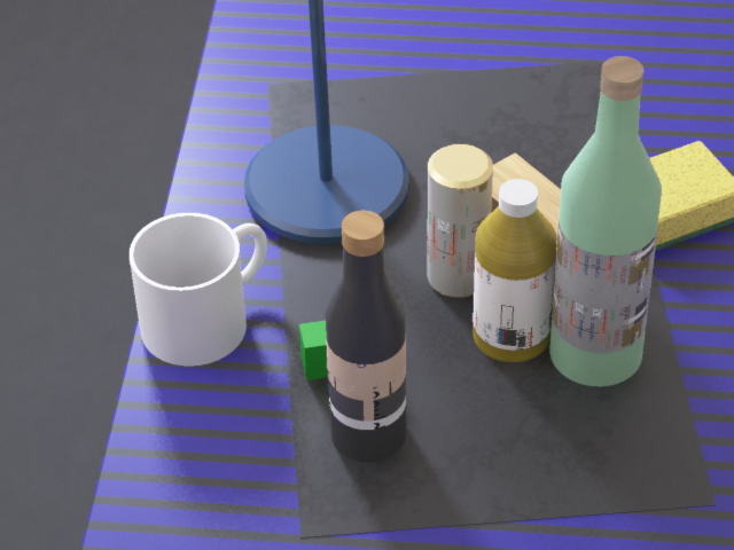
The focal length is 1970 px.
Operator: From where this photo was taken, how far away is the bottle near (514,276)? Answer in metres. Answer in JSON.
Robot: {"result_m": 1.55}
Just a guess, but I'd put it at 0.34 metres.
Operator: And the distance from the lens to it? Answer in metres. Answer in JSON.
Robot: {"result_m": 1.55}
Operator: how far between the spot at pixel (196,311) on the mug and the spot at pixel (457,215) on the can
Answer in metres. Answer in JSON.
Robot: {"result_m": 0.22}
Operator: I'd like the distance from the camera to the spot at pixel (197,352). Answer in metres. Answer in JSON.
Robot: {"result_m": 1.61}
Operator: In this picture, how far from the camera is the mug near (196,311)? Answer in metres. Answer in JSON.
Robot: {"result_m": 1.58}
